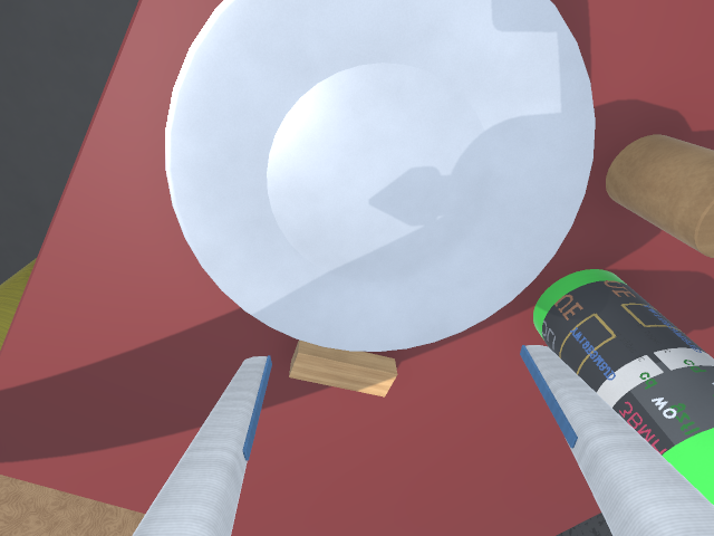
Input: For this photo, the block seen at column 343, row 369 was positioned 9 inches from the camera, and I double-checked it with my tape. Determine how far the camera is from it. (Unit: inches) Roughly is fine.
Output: 9 inches
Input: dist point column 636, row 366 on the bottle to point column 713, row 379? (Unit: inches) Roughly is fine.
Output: 1 inch
